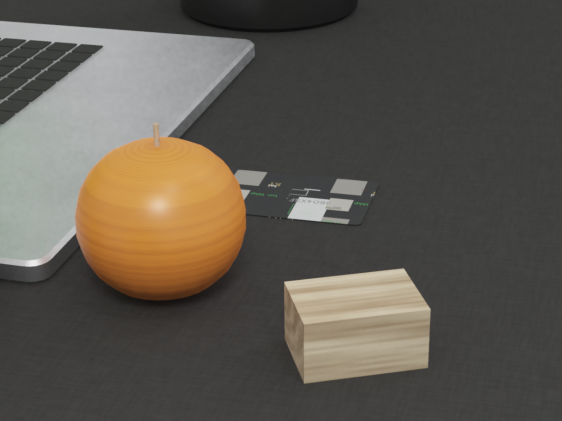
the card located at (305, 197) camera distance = 0.662 m
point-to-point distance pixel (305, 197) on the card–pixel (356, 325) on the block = 0.174 m
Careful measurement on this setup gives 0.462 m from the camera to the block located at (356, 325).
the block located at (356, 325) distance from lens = 0.462 m
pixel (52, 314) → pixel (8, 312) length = 0.018 m
